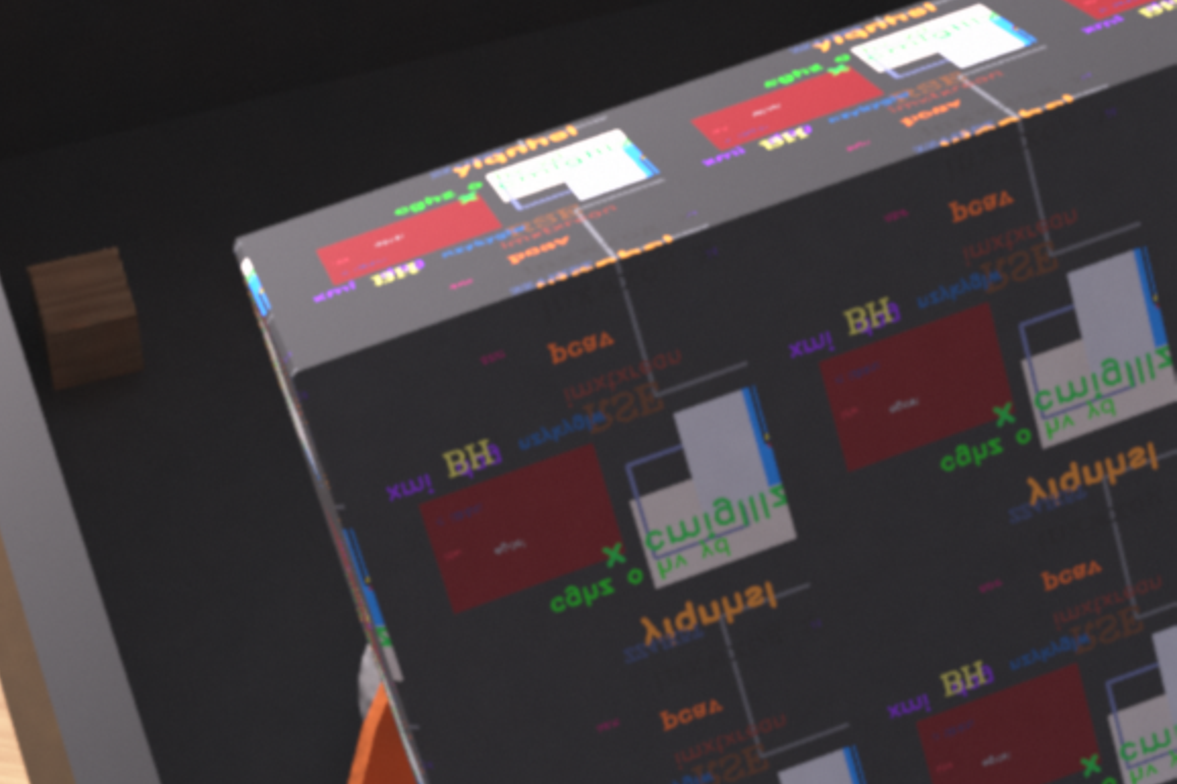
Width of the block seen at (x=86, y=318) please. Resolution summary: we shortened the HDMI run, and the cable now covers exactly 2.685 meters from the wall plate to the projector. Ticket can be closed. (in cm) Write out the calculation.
Depth ≈ 71.7 cm
Opposite edges: (37, 329), (132, 307)
Apparent size = √((132 - 37)² + (329 - 307)²) = 98 px
Focal length ≈ 3200 px
Physical size = depth · apparent size / focal length = 71.7 · 98 / 3200 = 2.2 cm
